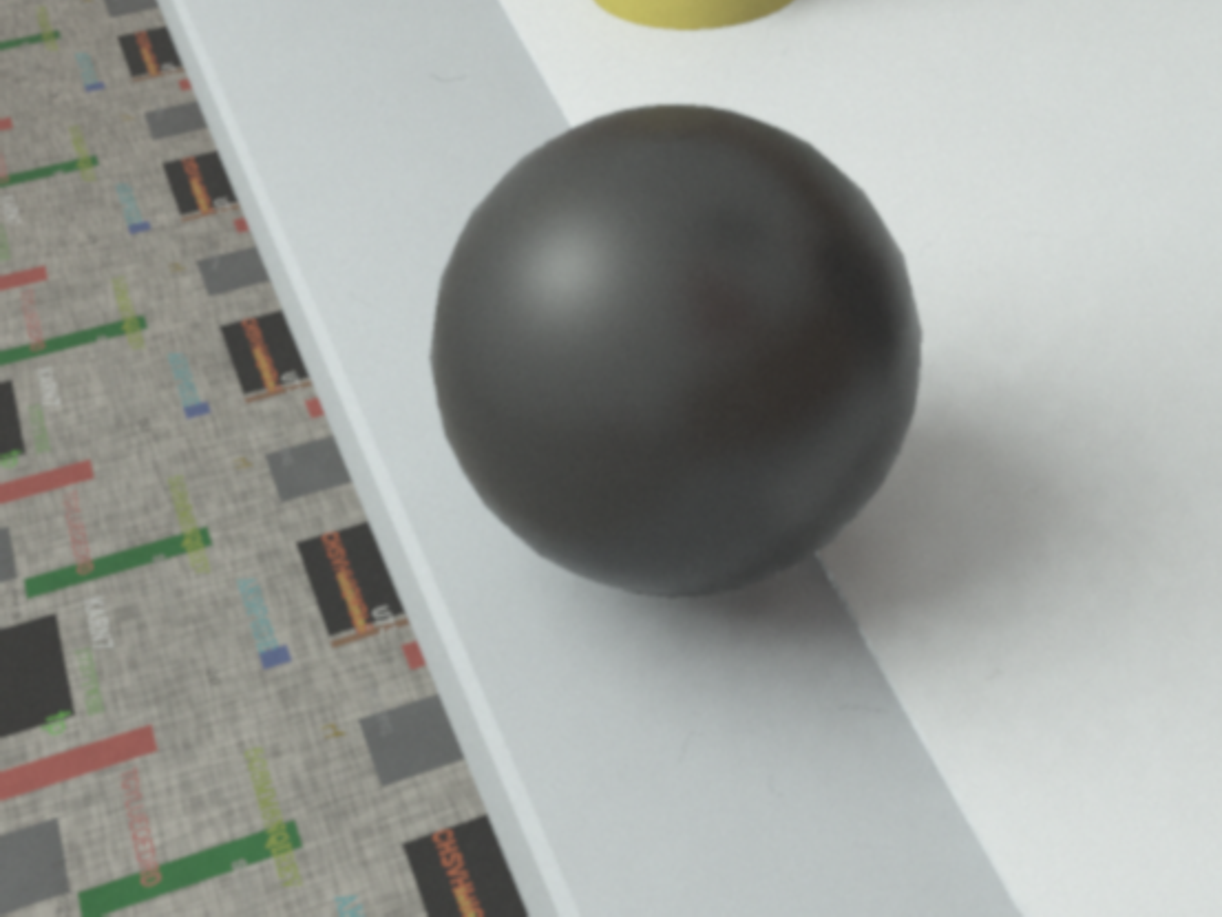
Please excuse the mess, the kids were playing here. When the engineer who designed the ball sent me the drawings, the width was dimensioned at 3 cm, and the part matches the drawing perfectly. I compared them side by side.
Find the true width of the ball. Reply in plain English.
The span of the ball from edge to edge is 3 cm.
